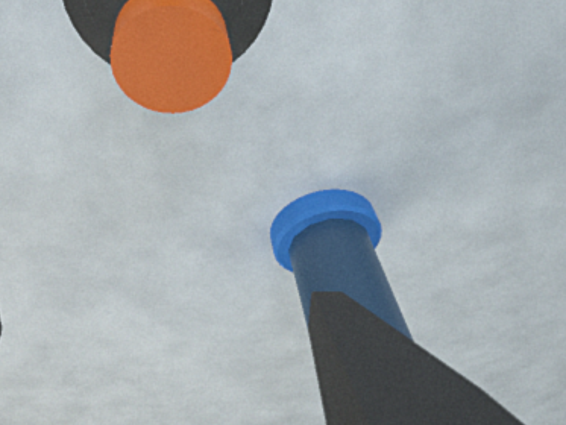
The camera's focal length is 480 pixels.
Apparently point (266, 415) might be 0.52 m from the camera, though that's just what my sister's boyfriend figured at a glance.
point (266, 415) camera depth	0.692 m.
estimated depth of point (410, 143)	0.364 m.
